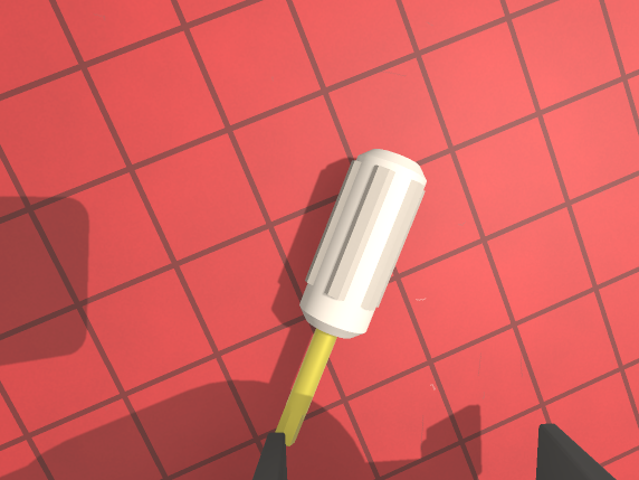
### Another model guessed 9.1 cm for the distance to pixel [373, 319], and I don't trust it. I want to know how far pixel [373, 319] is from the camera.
Approximately 12.6 cm.

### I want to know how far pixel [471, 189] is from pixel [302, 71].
Approximately 6.2 cm.

